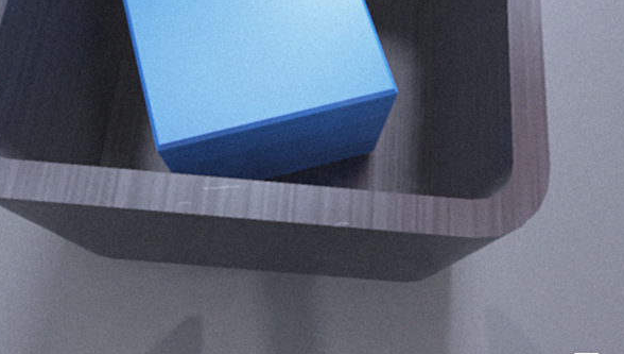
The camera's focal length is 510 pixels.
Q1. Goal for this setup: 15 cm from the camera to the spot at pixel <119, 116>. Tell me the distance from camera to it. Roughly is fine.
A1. 18 cm

